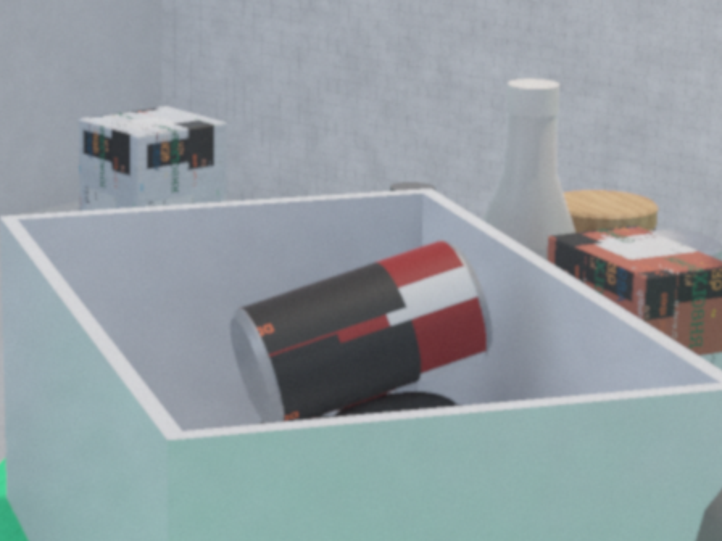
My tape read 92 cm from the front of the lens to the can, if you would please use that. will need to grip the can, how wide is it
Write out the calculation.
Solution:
Depth ~ 92.0 cm, as given
Endpoints: (342, 274), (382, 393)
Span in pixels = sqrt((382 - 342)**2 + (393 - 274)**2) = 126 px
Focal length ~ 2200 px
Actual span = depth * span in pixels / focal length = 92.0 * 126 / 2200 = 5.3 cm
